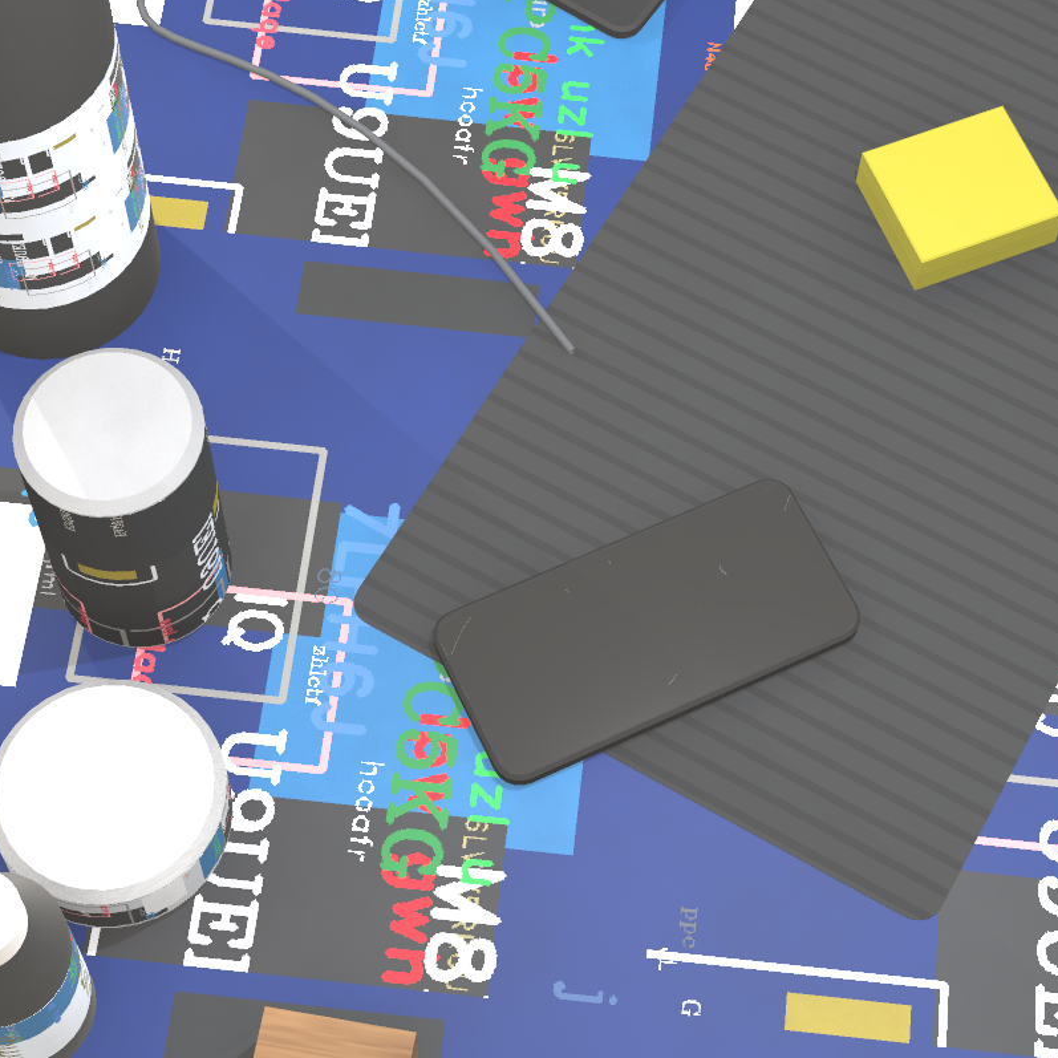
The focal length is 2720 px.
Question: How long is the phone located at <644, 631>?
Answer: 6 in

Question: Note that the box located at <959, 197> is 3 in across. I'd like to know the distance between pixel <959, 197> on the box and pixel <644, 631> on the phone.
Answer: 10 in

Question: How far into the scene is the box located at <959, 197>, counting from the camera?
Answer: 48 in

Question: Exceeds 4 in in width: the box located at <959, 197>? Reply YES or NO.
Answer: NO

